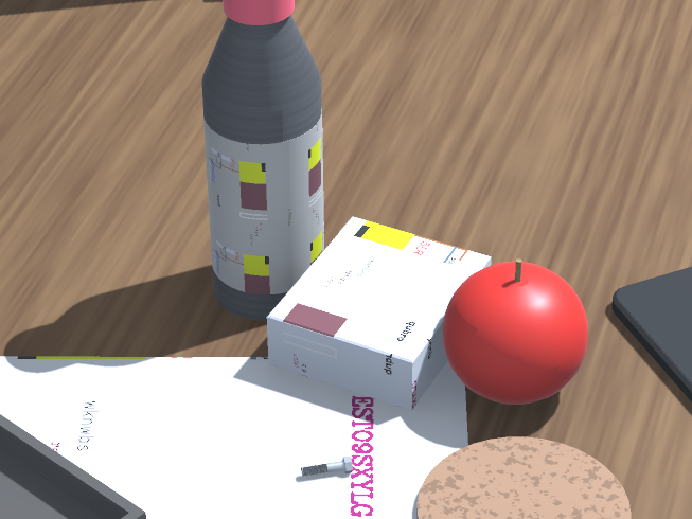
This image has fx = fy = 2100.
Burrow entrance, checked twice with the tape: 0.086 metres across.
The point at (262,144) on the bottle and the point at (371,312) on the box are 0.087 metres apart.
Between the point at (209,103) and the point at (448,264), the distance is 0.131 metres.
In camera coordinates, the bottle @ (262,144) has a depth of 0.891 metres.
